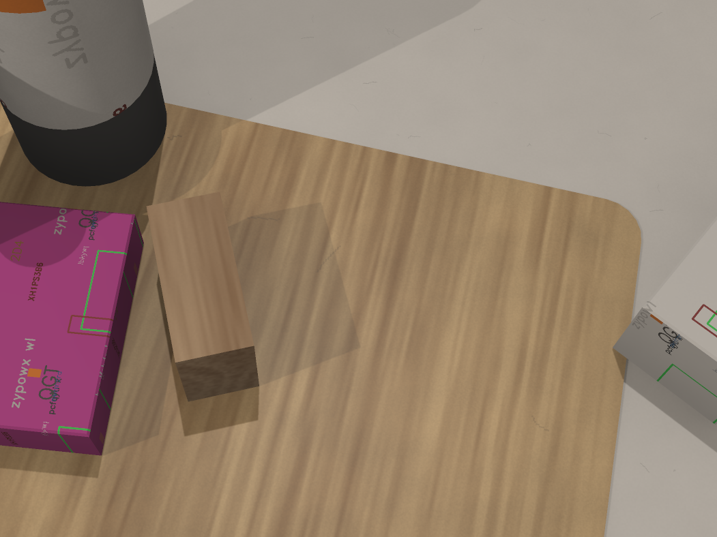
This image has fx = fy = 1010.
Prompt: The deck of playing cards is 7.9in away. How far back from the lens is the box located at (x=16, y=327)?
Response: 13.5in

